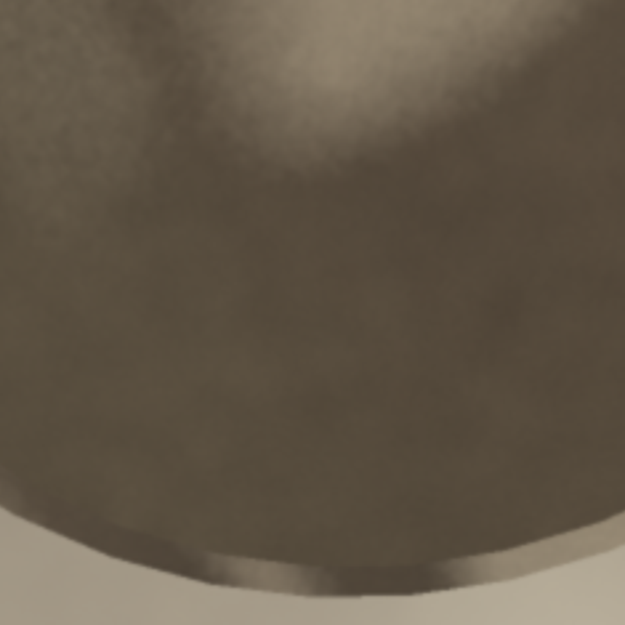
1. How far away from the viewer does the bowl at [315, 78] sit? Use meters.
About 0.079 m
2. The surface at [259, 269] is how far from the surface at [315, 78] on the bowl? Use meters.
About 0.017 m
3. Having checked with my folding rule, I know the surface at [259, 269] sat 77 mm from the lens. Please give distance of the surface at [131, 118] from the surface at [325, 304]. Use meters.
About 0.022 m
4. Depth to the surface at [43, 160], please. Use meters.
About 0.07 m
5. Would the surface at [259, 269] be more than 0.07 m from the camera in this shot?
Yep
